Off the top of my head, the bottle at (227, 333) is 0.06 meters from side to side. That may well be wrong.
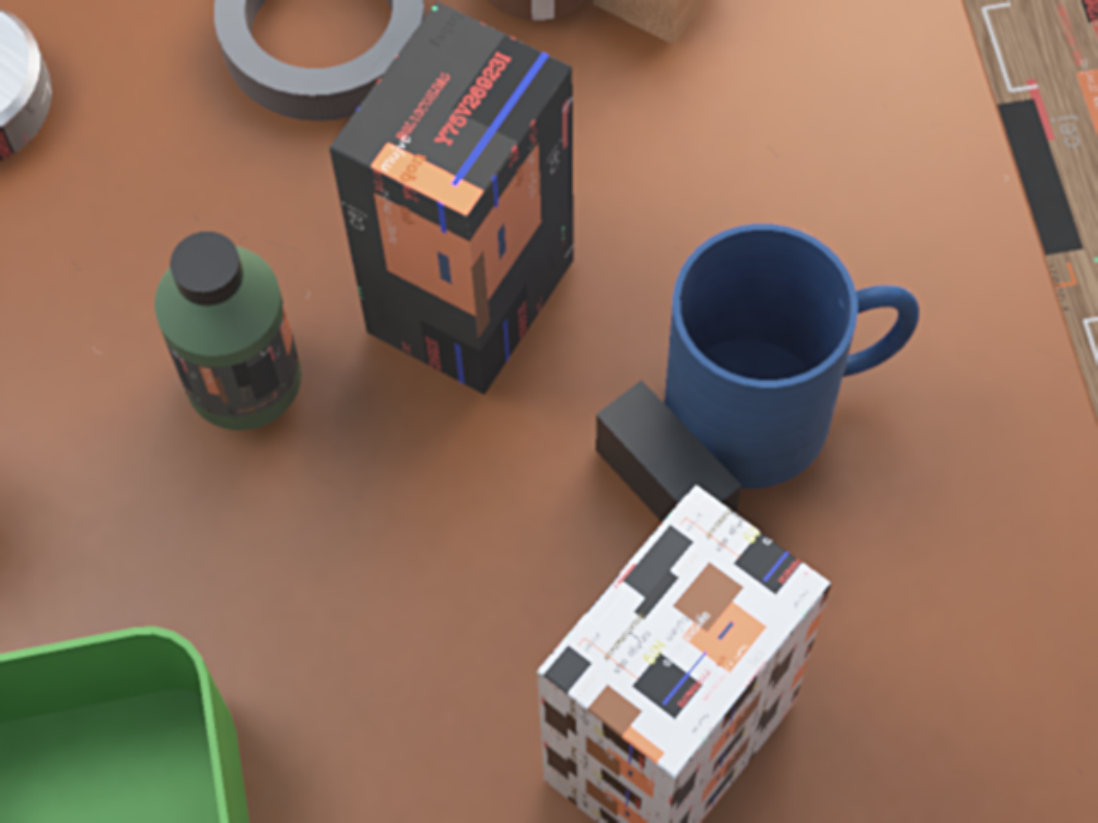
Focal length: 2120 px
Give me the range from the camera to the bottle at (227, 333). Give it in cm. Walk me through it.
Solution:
True span ≈ 5.5 cm
Edge pixels: (169, 349), (286, 310)
Apparent span = √((286 − 169)² + (349 − 310)²) = 123 px
Depth = focal length × true span / apparent span = 2120 × 5.5 / 123 = 94.8 cm
